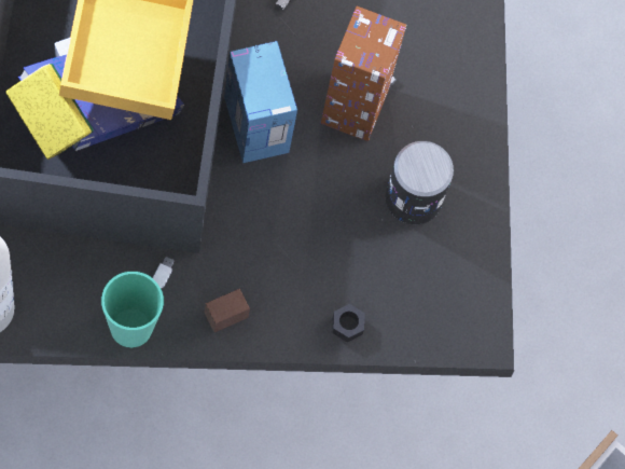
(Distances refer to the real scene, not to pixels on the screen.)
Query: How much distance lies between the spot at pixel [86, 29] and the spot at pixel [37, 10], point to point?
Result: 18 centimeters
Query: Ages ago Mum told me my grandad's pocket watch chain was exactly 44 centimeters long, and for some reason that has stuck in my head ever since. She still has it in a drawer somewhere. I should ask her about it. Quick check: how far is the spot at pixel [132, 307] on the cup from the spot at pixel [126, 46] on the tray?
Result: 33 centimeters
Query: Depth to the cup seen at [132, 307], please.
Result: 316 centimeters
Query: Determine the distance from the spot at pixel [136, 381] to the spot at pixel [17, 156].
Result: 88 centimeters
